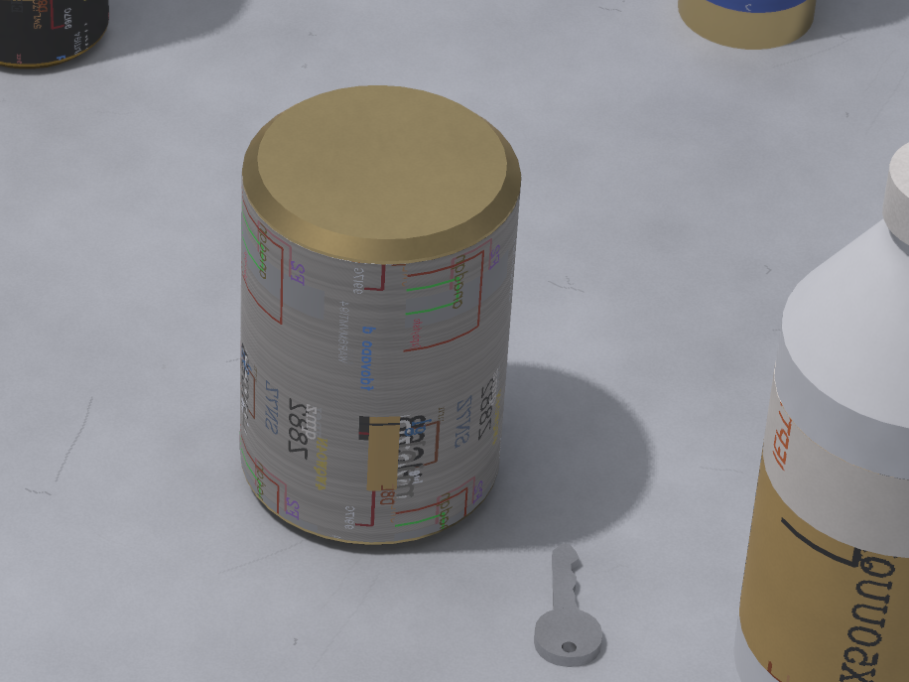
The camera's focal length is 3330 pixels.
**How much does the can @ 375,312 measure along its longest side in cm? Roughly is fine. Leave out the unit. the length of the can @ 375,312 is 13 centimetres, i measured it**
13

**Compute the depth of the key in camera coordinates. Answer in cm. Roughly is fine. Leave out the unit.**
93

